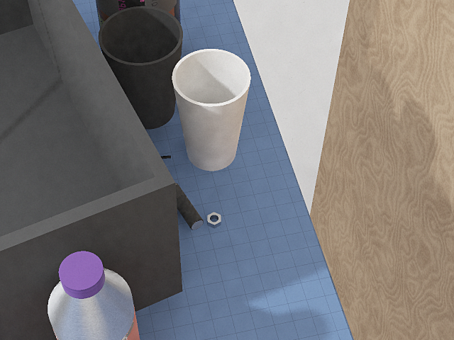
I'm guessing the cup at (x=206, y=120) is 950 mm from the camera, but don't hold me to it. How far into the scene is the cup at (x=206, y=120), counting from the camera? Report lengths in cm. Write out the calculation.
Real size ≈ 6.1 cm
Endpoints: (178, 109), (244, 109)
Apparent size = 244 − 178 = 66 px
Focal length ≈ 780 px
Depth = focal length × real size ÷ apparent size = 780 × 6.1 ÷ 66 = 72.1 cm
